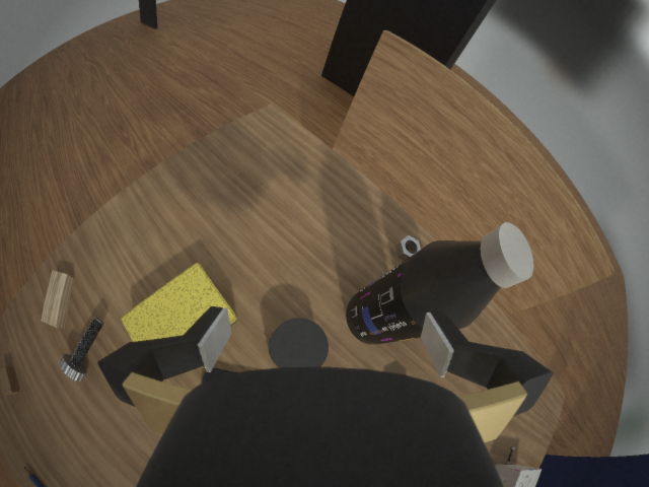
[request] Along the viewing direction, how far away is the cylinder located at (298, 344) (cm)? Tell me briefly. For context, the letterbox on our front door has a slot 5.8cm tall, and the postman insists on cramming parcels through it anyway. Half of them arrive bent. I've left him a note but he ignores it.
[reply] Estimated at 19 cm.
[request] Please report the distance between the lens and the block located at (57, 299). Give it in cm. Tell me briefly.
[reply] About 15 cm.
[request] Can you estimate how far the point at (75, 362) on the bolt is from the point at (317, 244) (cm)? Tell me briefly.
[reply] They're about 27.6 cm apart.
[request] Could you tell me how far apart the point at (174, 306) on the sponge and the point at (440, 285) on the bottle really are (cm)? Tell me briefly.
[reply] They're about 19 cm apart.
